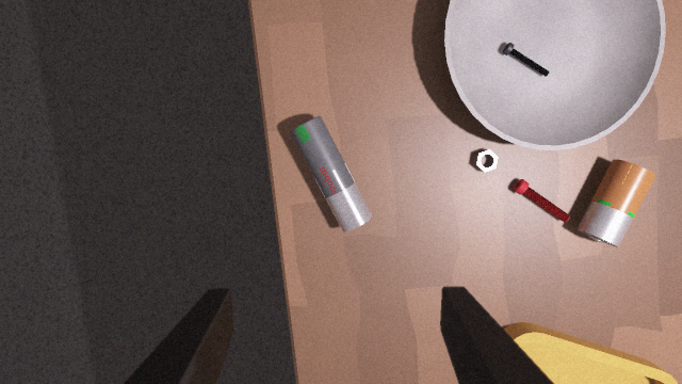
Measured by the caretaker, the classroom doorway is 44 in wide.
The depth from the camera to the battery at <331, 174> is 11.8 in.
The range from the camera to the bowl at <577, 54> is 12.5 in.
